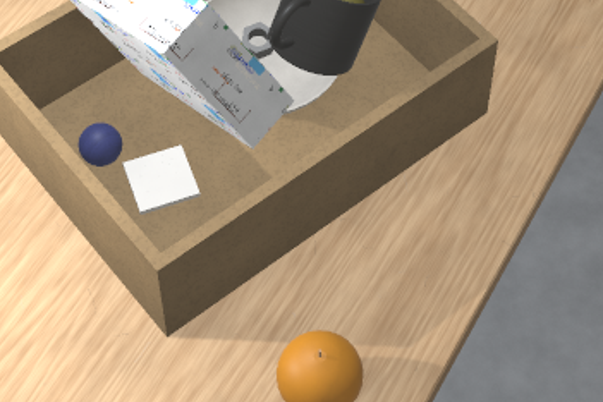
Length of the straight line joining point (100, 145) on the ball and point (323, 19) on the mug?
0.8 ft
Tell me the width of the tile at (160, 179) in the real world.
0.2 ft
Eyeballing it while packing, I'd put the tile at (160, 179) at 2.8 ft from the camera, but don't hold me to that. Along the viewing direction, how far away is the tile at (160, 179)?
4.9 ft
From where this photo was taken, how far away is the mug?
4.8 ft
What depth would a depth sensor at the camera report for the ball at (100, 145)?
4.9 ft
